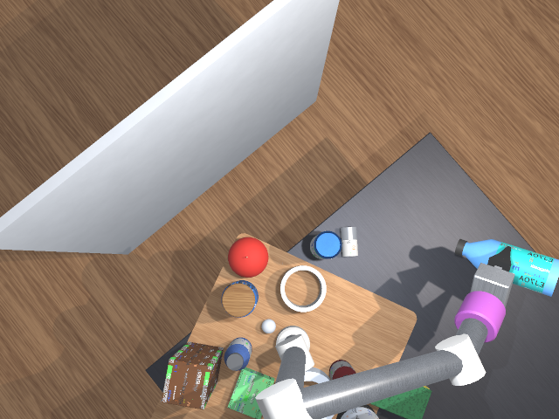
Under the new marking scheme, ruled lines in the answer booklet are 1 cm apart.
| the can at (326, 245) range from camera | 97.4 cm |
